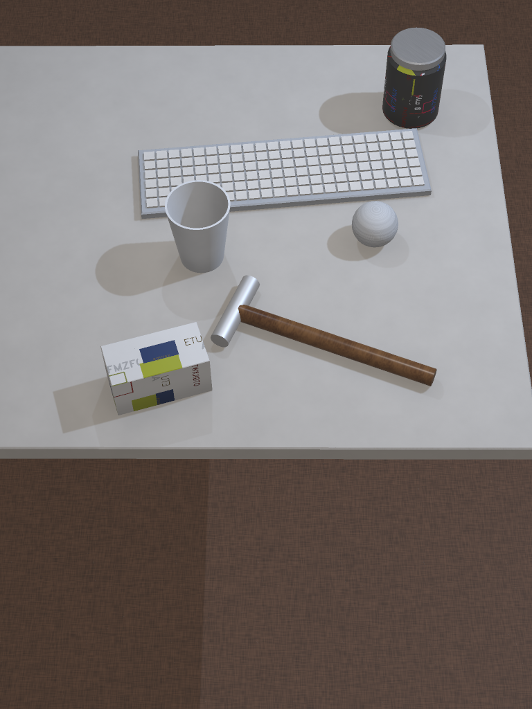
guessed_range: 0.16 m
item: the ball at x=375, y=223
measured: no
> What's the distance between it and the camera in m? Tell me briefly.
The ball at x=375, y=223 sits 1.66 m from the camera.
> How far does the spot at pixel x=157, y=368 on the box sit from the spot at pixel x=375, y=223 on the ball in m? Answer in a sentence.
A straight line from the spot at pixel x=375, y=223 on the ball to the spot at pixel x=157, y=368 on the box would be 0.39 m long.
